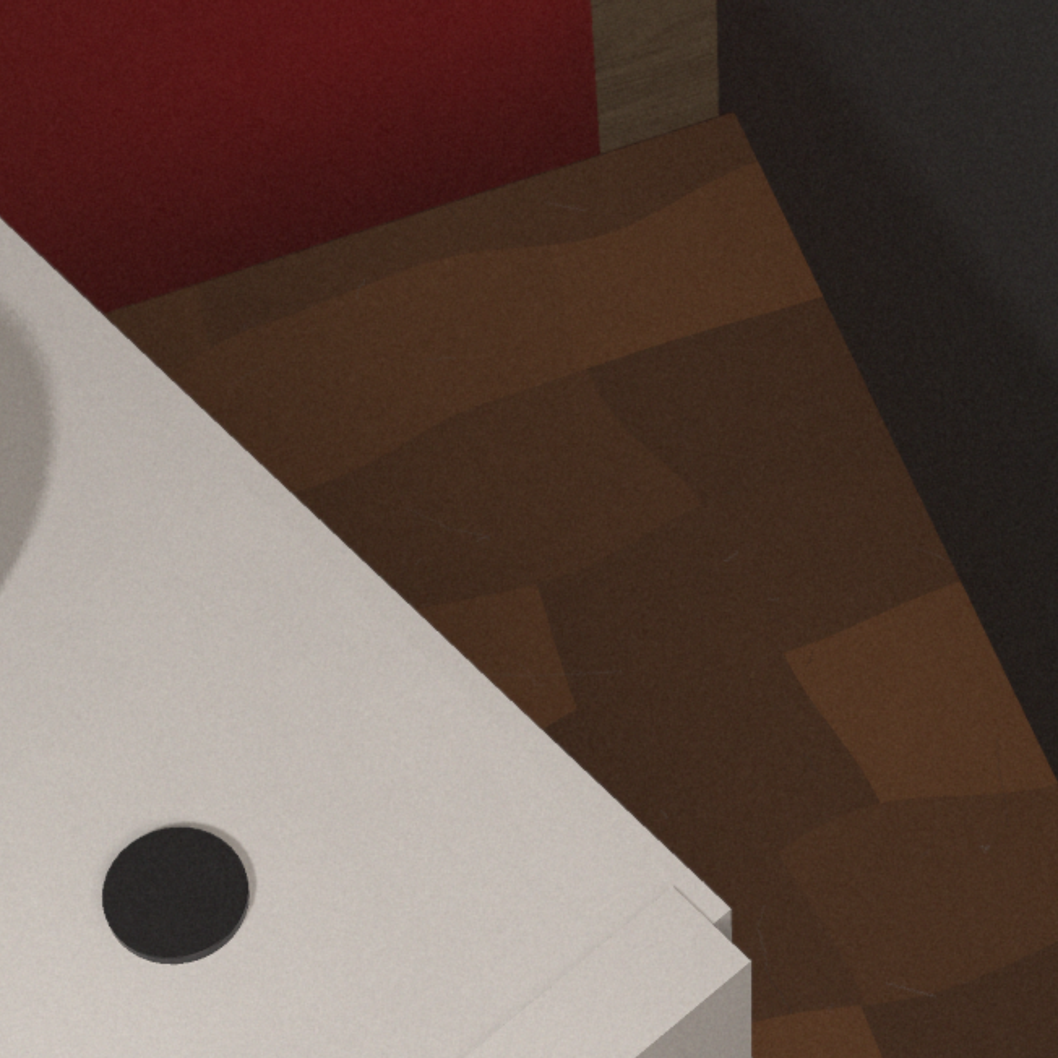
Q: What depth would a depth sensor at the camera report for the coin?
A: About 497 millimeters.
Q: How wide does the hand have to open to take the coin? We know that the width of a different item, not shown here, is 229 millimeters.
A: About 20 millimeters.
